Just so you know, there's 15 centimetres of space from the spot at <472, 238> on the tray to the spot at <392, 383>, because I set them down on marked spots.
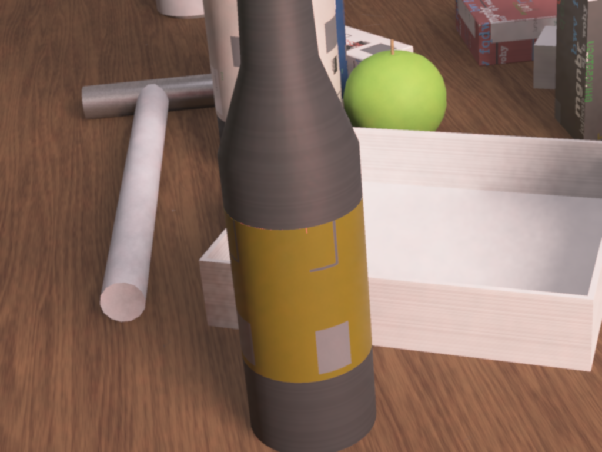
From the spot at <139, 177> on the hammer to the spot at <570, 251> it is 27.9 centimetres.
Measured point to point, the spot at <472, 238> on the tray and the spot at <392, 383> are 15 centimetres apart.
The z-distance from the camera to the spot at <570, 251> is 65.8 centimetres.
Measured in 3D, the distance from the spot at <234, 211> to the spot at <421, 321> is 14.5 centimetres.
